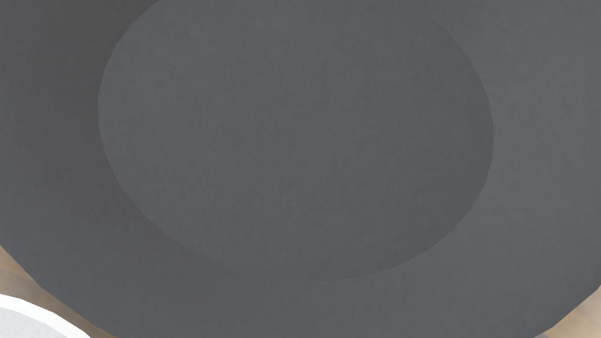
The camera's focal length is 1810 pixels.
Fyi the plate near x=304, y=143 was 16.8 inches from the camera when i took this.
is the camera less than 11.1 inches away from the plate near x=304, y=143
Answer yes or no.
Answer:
no
